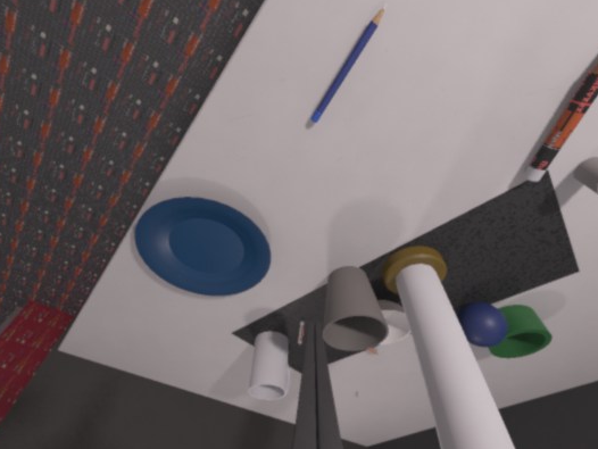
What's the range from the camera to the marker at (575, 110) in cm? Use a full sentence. The distance from the camera to the marker at (575, 110) is 29.7 centimetres.
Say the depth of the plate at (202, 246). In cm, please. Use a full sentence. The plate at (202, 246) has a depth from the camera of 42.2 centimetres.
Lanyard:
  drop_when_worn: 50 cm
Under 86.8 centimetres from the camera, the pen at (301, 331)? yes
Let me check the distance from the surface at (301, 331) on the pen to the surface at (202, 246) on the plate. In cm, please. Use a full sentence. A straight line from the surface at (301, 331) on the pen to the surface at (202, 246) on the plate would be 25.5 centimetres long.
